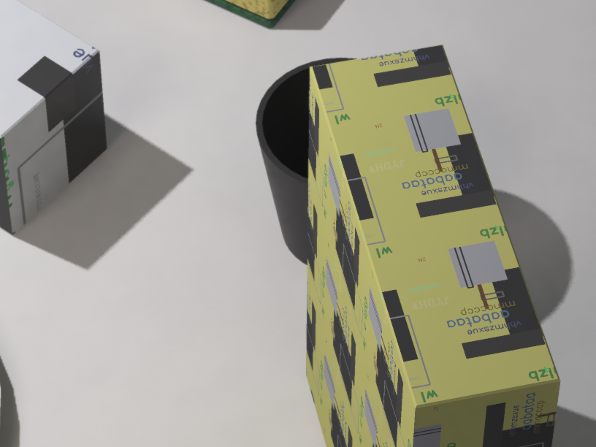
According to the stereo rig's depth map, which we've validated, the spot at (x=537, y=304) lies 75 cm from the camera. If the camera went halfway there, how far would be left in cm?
37.5
